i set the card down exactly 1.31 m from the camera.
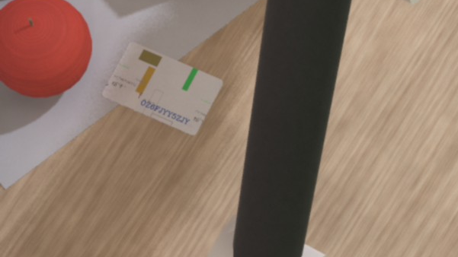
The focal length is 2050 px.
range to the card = 1.31 m
